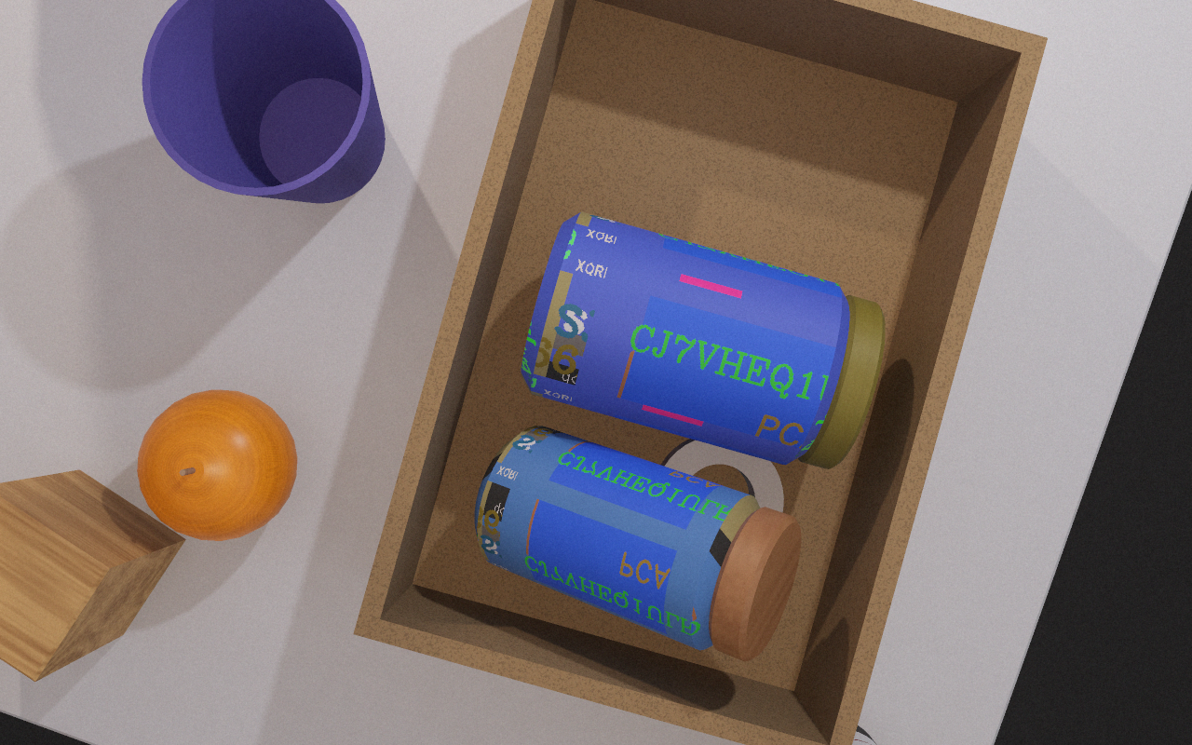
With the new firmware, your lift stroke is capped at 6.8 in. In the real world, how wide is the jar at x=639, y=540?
2.4 in
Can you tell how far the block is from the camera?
15.9 in
